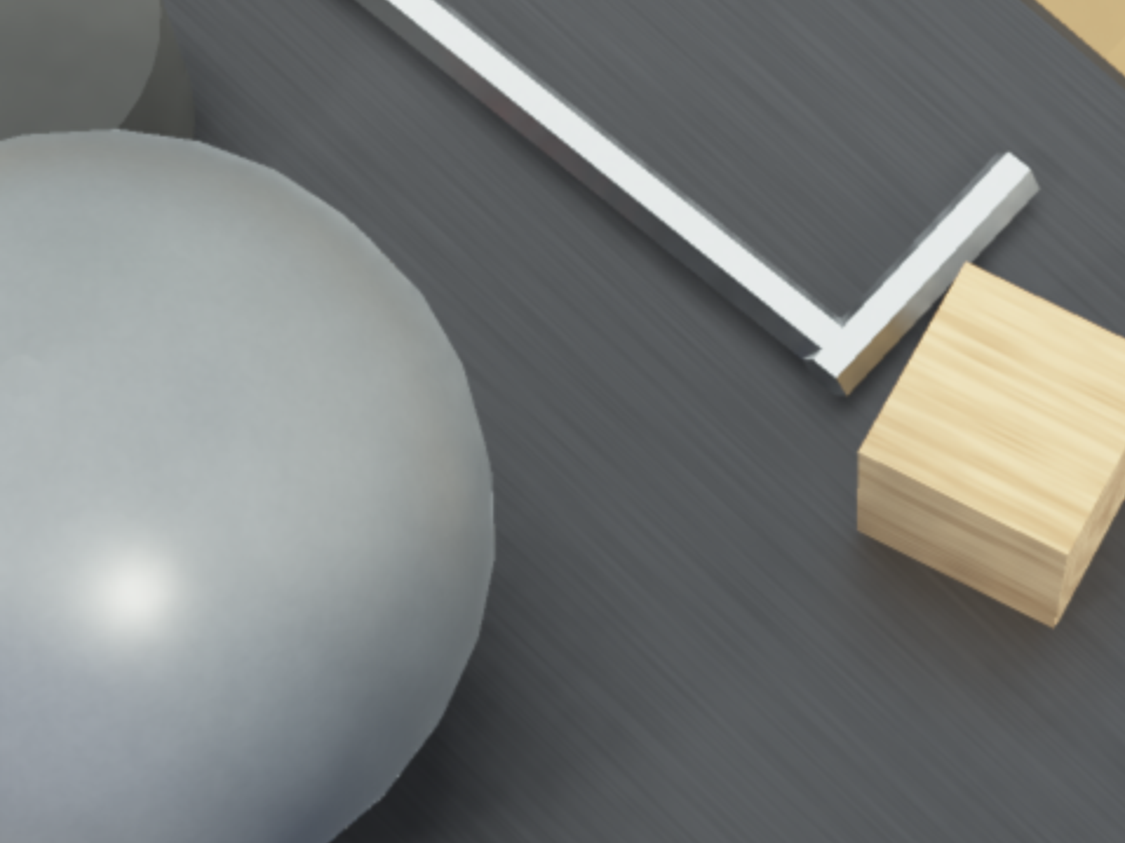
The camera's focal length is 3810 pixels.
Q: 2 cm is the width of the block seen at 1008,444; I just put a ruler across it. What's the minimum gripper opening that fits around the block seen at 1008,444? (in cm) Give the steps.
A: Actual size = 2.0 cm (from the question)
There's nothing to calculate: the width is 2.0 cm.
